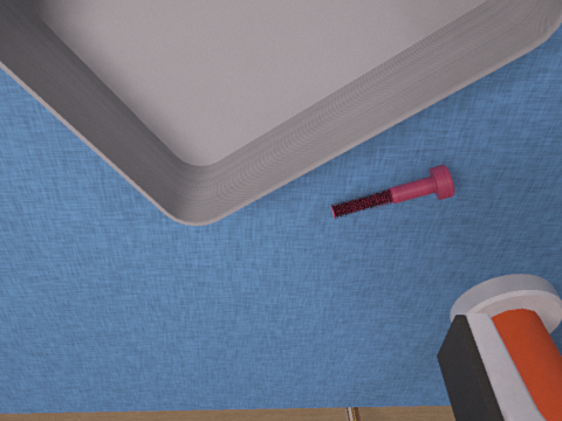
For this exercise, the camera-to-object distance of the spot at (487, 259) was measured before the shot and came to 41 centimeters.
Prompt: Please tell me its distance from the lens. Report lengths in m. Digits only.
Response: 0.41

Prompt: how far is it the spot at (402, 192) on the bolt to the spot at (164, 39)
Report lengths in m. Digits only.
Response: 0.178

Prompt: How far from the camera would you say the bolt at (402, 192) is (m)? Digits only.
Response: 0.336

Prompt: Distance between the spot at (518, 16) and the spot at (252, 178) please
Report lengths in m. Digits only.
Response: 0.154

